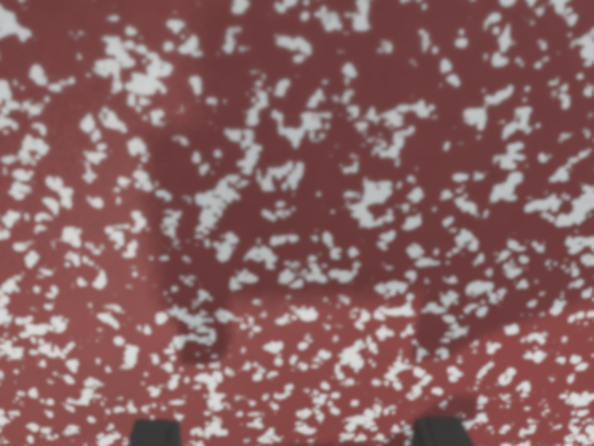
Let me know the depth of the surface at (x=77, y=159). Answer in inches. 4.3
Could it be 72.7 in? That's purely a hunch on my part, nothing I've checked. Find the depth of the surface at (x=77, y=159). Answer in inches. 4.3
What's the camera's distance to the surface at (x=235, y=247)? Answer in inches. 4.9
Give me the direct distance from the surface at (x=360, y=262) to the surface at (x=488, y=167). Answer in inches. 1.3
